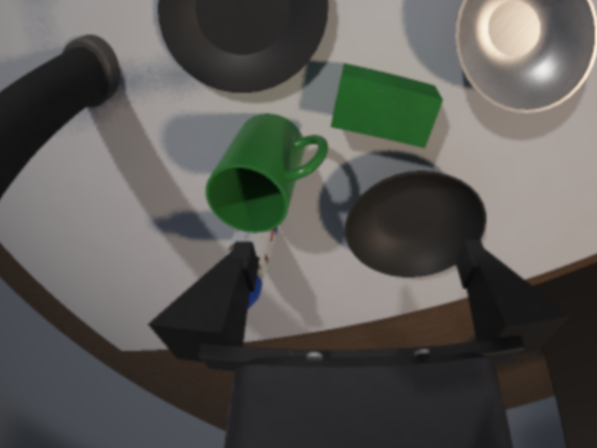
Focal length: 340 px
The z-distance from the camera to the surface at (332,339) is 90.4 inches.
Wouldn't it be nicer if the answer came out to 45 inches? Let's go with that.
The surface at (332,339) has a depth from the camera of 90.4 inches.
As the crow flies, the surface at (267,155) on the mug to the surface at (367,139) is 4.8 inches.
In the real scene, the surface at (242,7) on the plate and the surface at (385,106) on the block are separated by 6.5 inches, point to point.
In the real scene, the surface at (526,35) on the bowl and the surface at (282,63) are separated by 9.5 inches, point to point.
